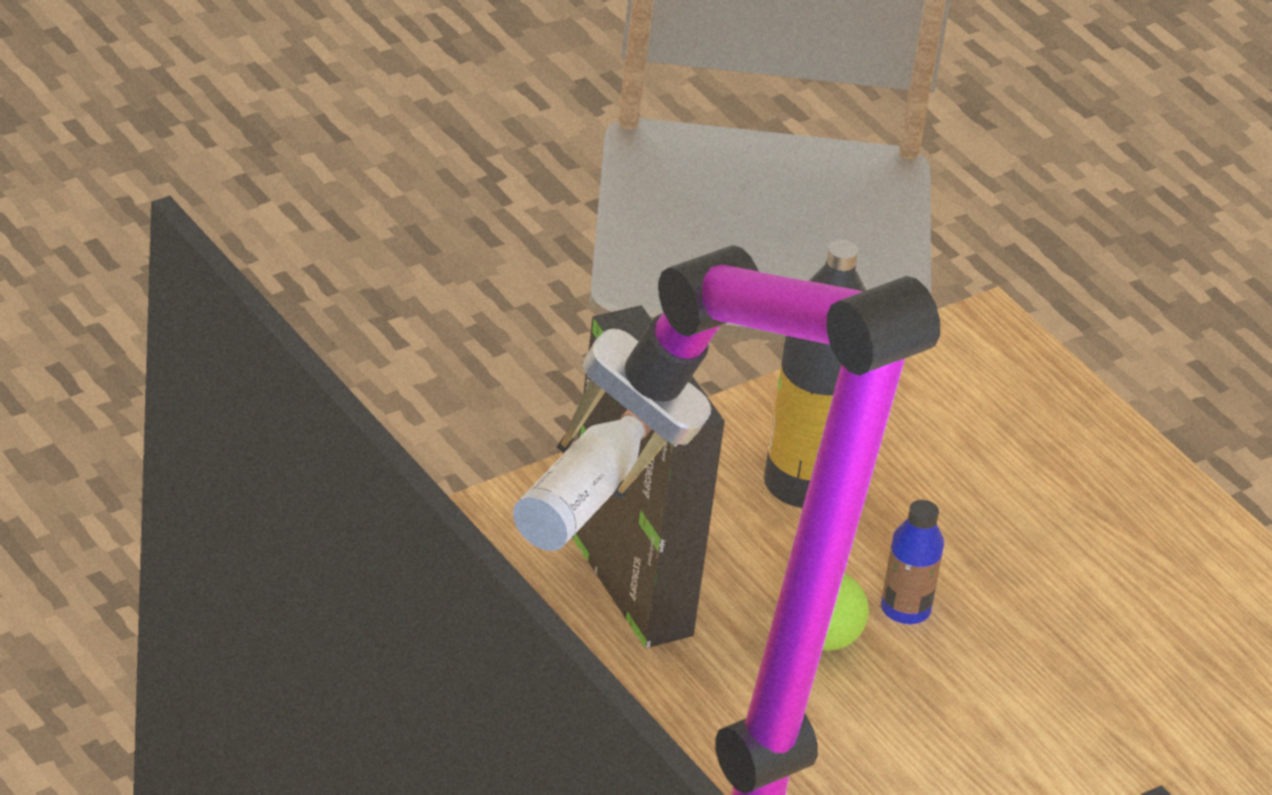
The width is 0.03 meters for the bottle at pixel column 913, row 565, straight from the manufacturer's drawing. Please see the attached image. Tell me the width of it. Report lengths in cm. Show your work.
Physical span = 3.0 cm (from the question)
So the width is 3.0 cm.
